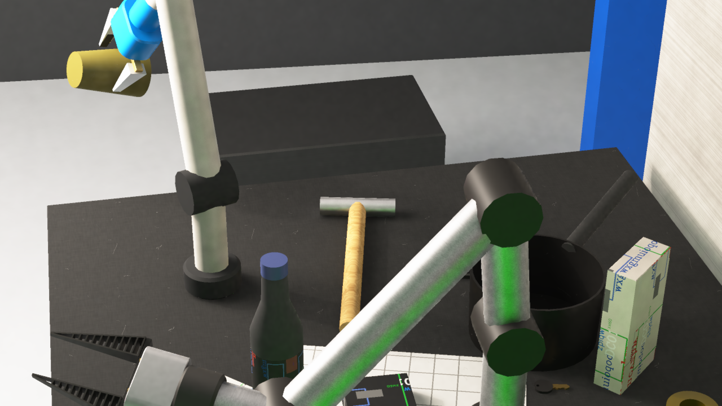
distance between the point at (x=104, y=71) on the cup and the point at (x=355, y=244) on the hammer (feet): 1.5
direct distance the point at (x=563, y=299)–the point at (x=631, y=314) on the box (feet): 0.7
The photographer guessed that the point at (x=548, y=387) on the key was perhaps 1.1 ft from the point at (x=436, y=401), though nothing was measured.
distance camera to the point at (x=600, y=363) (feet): 5.3
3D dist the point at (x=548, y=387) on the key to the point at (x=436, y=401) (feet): 0.5
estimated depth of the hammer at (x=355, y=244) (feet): 6.1
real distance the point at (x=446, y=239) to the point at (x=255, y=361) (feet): 1
